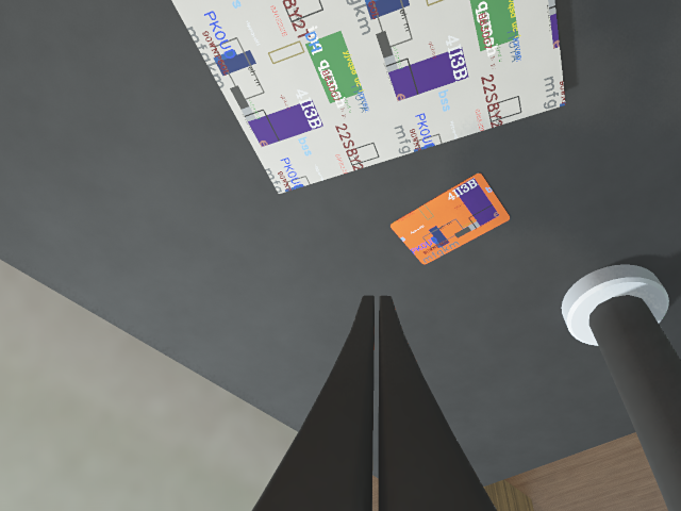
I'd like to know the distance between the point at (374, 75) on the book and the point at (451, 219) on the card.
approx 138 millimeters
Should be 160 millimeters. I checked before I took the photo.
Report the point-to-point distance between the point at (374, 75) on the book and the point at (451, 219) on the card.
It comes to 160 millimeters.
